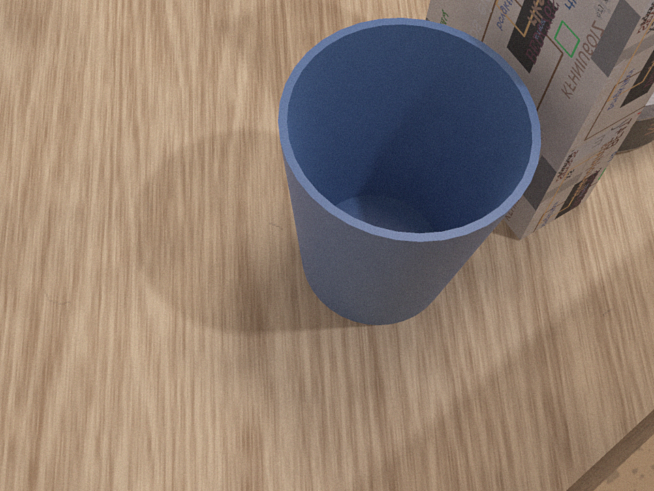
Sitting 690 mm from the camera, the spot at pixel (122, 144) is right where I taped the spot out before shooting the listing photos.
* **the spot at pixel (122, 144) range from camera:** 690 mm
